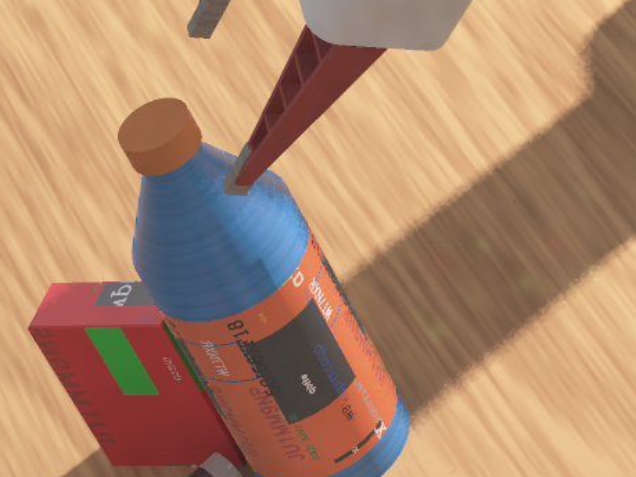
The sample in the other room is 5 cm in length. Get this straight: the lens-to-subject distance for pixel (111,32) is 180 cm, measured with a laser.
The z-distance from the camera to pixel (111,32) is 180 cm.
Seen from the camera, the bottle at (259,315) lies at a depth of 143 cm.
